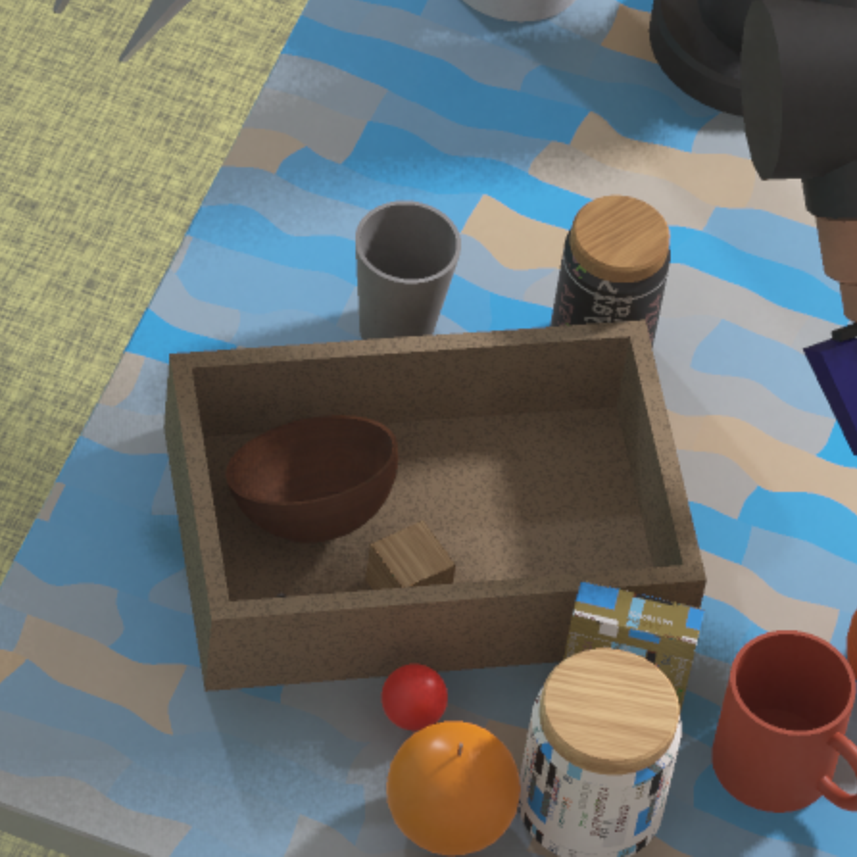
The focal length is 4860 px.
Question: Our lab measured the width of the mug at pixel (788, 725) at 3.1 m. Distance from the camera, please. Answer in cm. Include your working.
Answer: 3.1 m can't be right, so I'll go by the picture.
Physical size ≈ 7.8 cm
Endpoints: (720, 723), (849, 719)
Apparent size = √((849 - 720)² + (723 - 719)²) = 129 px
Depth = focal length × physical size / apparent size = 4860 × 7.8 / 129 = 293.9 cm
